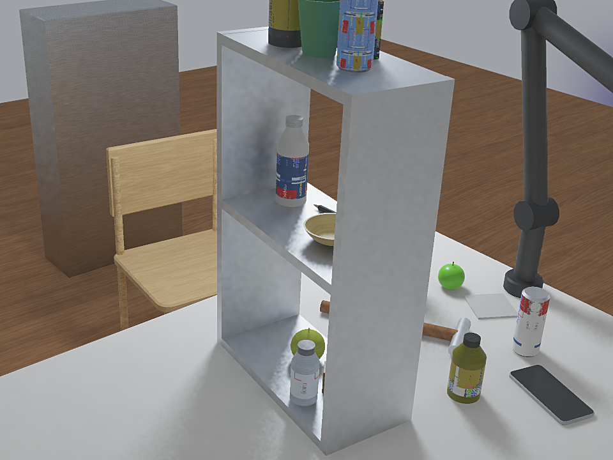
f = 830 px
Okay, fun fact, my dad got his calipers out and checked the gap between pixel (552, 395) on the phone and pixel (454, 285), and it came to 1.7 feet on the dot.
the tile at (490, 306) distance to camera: 7.9 feet
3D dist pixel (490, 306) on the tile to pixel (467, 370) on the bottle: 1.6 feet
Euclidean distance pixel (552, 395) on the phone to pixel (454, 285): 1.7 feet
